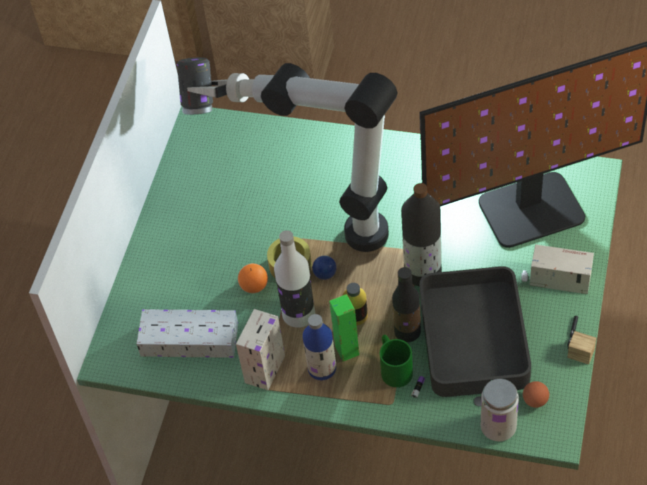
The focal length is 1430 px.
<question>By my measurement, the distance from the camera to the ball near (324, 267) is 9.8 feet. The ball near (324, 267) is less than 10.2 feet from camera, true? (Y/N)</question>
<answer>Y</answer>
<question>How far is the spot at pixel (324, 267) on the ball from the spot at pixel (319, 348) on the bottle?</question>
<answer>0.8 feet</answer>
